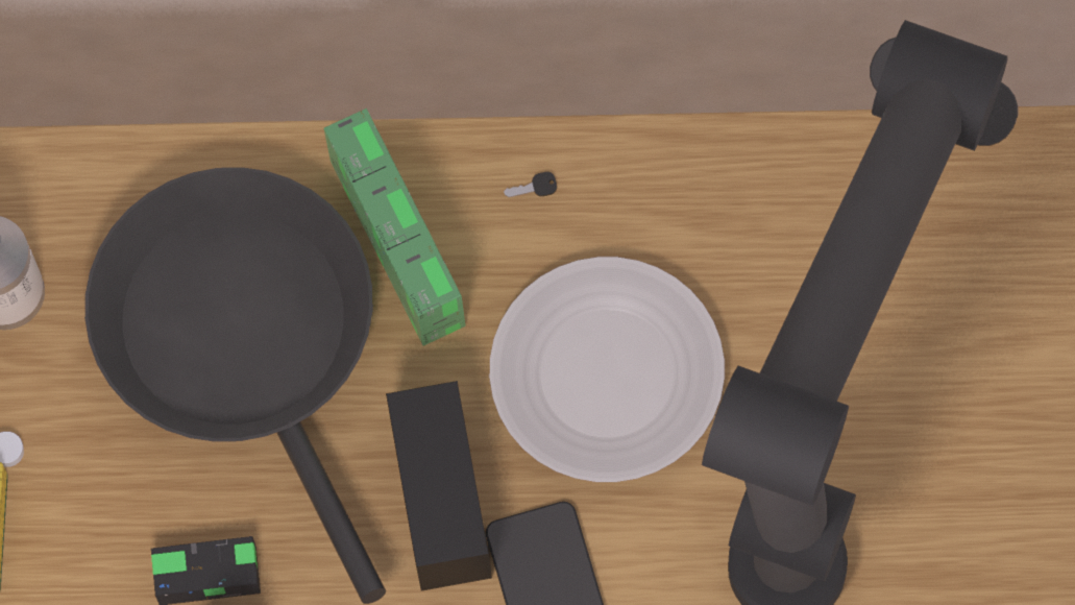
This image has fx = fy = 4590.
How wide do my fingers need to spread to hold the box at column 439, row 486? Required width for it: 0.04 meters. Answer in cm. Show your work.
Depth ≈ 372.6 cm
Edge pixels: (403, 492), (474, 479)
Span in the image = √((474 − 403)² + (492 − 479)²) = 72 px
Real span = depth × span in the image ÷ focal length = 372.6 × 72 ÷ 4590 = 5.8 cm
